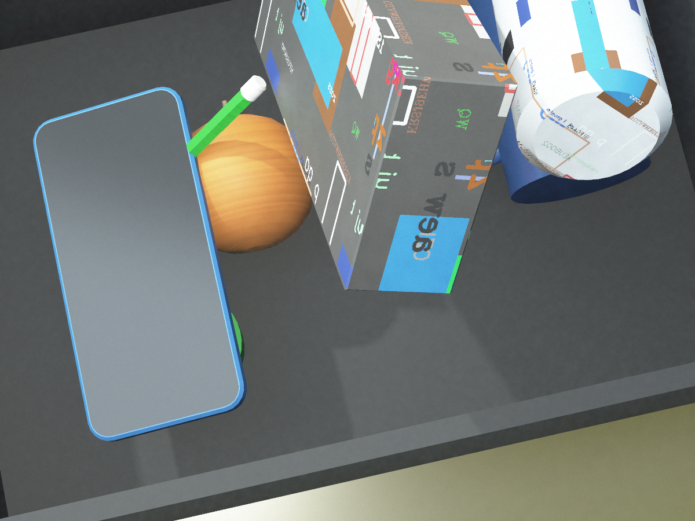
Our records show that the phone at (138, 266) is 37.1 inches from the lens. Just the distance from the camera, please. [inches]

37.1 inches

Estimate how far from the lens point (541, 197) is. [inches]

~39.9 inches

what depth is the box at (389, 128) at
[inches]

~28.1 inches

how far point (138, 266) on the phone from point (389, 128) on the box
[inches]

~11 inches

